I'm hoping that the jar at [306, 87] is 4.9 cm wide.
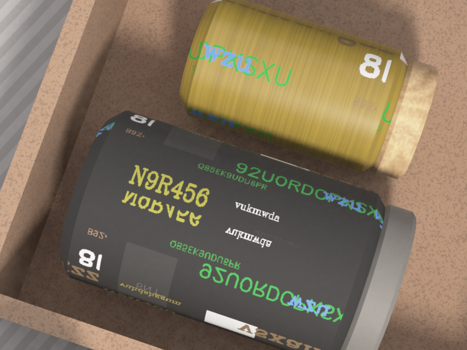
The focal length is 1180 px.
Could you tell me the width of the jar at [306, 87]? 6.1 cm.
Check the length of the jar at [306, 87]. 11.4 cm.
